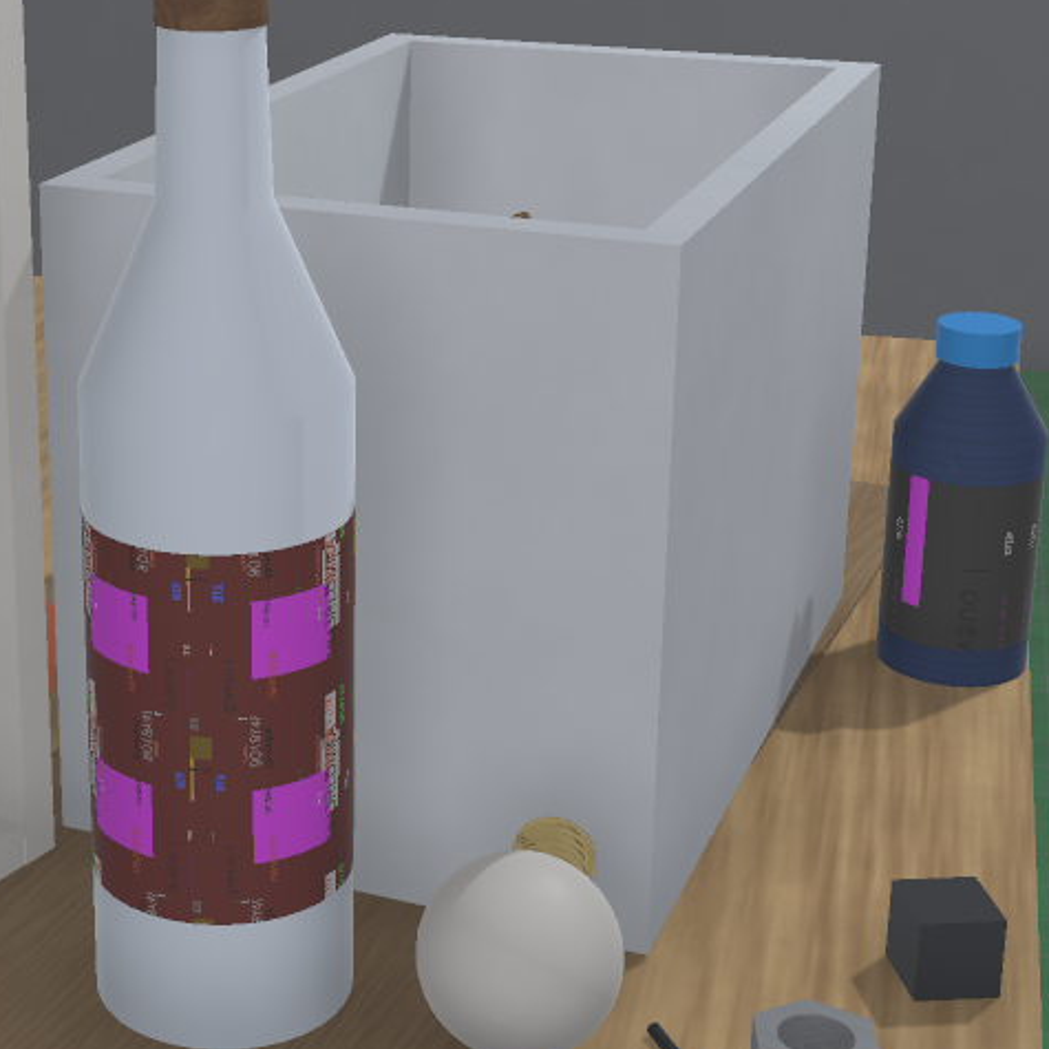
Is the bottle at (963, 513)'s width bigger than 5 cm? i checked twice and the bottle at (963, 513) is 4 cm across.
No
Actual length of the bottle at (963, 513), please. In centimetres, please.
Roughly 10 cm
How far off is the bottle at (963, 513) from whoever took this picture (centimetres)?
Roughly 63 cm
